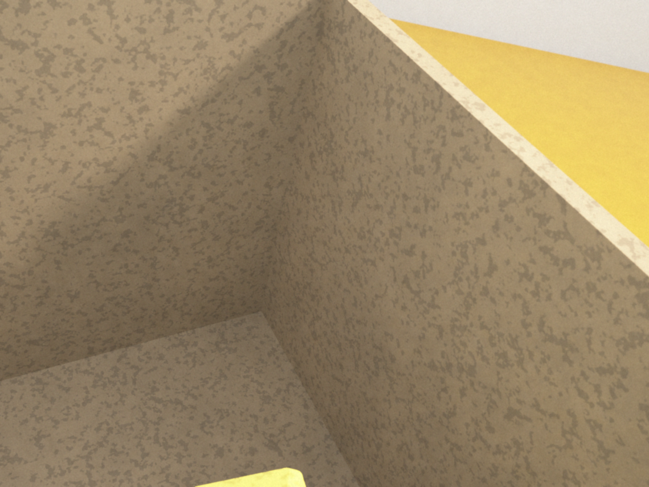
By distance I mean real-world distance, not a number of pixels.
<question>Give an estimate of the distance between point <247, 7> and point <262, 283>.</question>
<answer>I get 14 centimetres.</answer>
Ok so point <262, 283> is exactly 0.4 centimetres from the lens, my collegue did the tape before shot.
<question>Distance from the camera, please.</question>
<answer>0.4 centimetres can't be right. It looks like about 30 centimetres.</answer>
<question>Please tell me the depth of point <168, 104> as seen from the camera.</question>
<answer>21 centimetres from the camera.</answer>
